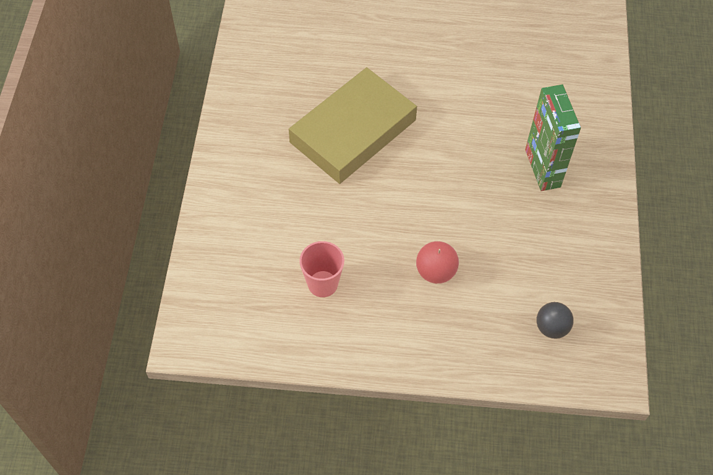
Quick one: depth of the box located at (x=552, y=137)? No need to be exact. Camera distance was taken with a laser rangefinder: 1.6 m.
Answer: 1.6 m
